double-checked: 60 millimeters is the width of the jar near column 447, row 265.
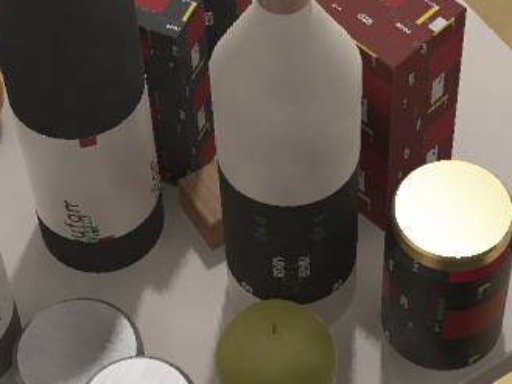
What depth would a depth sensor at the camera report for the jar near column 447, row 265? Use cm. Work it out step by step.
Physical size = 6.0 cm (from the question)
Edge pixels: (384, 254), (509, 275)
Apparent size = √((509 − 384)² + (275 − 254)²) = 127 px
Focal length ≈ 1620 px
Distance = focal length × physical size ÷ apparent size = 1620 × 6.0 ÷ 127 = 76.5 cm
